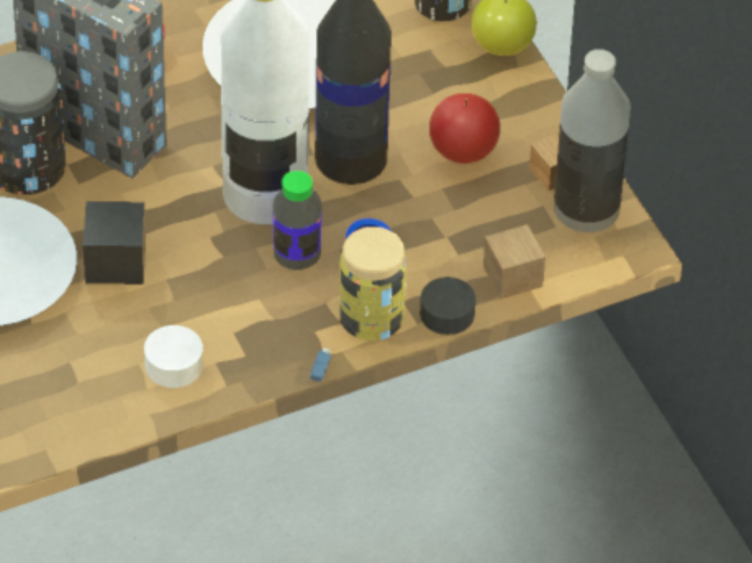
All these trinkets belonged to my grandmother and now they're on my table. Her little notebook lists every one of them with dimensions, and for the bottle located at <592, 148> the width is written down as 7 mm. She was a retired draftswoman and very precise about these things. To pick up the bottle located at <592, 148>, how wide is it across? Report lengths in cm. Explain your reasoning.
7 mm can't be right, so I'll go by the picture.
Distance ≈ 386.0 cm
Edges: (560, 137), (626, 144)
Size in pixels = √((626 - 560)² + (144 - 137)²) = 66 px
Focal length ≈ 3840 px
Real size = distance × size in pixels / focal length = 386.0 × 66 / 3840 = 6.6 cm
